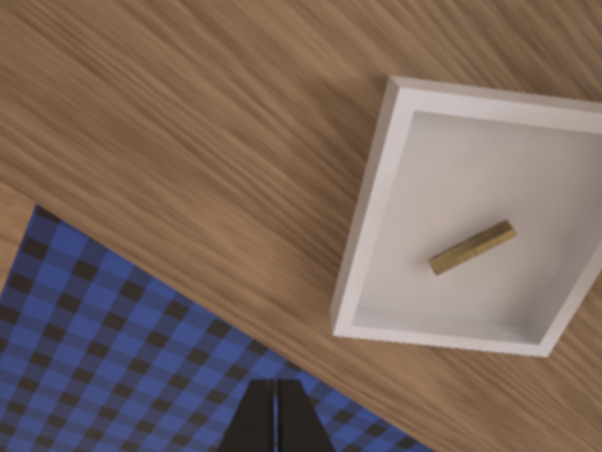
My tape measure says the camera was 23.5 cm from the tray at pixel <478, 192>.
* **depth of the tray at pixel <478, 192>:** 23.5 cm
